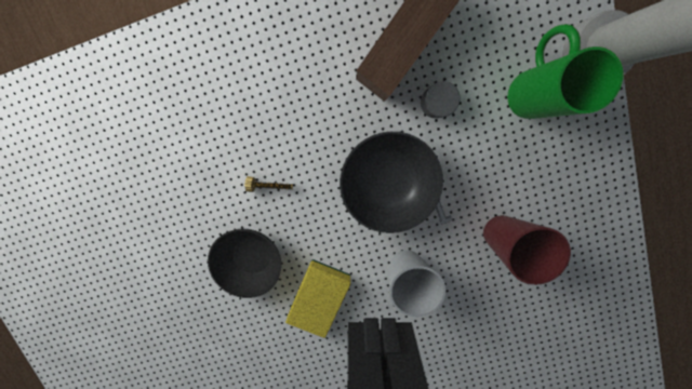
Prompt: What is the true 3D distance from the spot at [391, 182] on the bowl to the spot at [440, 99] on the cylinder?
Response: 13.2 cm

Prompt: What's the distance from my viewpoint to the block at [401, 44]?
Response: 34.2 cm

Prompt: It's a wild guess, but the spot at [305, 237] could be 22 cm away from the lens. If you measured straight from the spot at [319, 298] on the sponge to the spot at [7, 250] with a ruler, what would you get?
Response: 52.6 cm

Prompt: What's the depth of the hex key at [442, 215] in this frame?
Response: 43.6 cm

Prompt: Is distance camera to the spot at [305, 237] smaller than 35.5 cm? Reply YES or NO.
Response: NO

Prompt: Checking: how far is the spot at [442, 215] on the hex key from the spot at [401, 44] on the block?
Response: 24.6 cm

